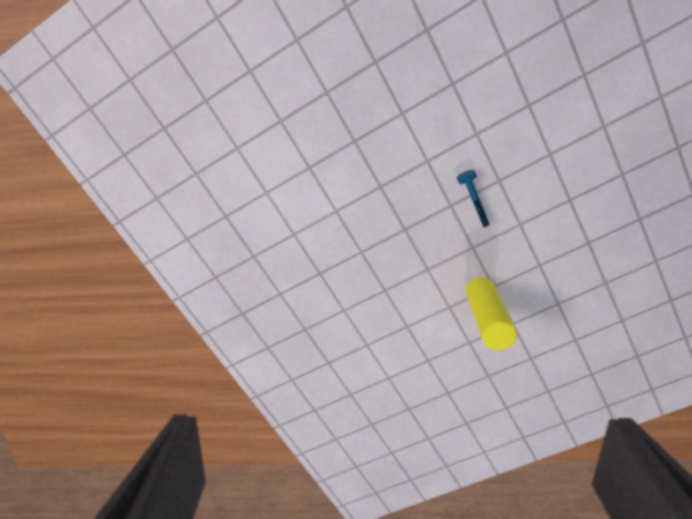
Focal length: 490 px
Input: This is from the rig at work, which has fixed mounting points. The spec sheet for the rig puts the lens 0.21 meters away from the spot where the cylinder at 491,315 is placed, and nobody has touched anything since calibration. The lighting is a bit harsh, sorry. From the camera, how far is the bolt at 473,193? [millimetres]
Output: Approx. 222 mm.
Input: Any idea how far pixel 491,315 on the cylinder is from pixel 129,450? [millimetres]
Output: Approx. 239 mm.
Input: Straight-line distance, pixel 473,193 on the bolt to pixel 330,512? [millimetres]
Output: Approx. 1013 mm.
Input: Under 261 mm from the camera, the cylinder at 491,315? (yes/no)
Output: Yes.
